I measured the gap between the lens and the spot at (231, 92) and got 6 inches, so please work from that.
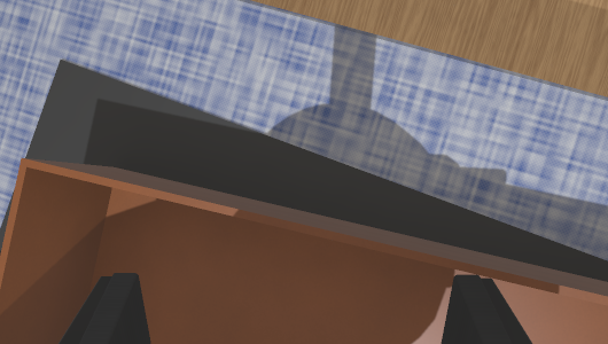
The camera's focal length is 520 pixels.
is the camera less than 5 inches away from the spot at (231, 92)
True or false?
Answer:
False.
